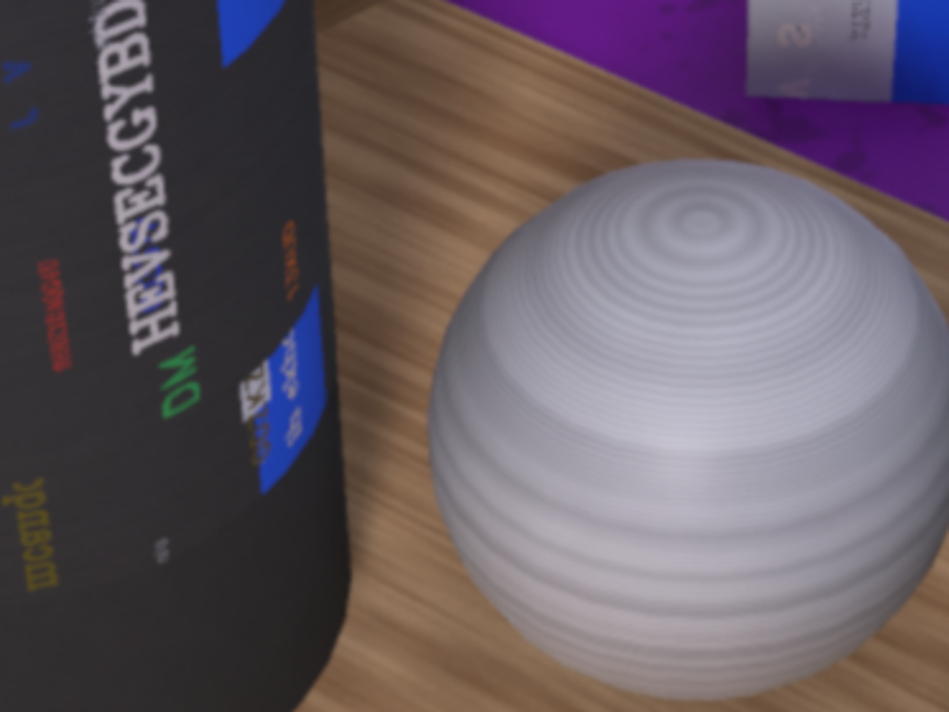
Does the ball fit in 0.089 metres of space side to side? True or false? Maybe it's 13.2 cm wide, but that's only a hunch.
true
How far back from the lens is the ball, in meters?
0.417 metres
